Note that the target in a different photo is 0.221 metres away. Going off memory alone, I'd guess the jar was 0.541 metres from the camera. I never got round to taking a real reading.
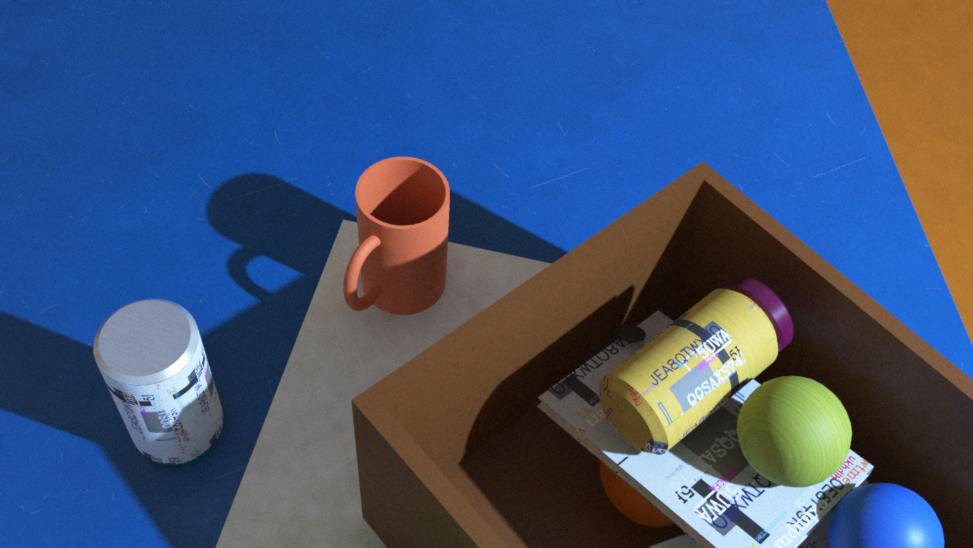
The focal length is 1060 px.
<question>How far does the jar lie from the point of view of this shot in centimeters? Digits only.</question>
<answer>65.3</answer>
